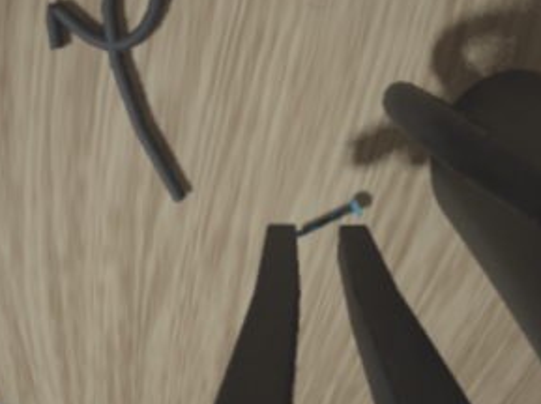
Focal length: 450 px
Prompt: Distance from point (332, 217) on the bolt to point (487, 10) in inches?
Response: Approx. 3.6 inches.

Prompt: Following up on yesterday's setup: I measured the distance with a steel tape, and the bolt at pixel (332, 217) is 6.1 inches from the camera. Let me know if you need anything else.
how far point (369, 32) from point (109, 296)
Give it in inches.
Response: Approx. 5.6 inches.

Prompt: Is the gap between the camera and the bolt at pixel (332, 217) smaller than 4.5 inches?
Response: No.

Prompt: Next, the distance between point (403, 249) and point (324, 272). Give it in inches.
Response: Approx. 1.2 inches.

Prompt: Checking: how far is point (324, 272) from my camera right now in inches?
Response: Approx. 6.7 inches.

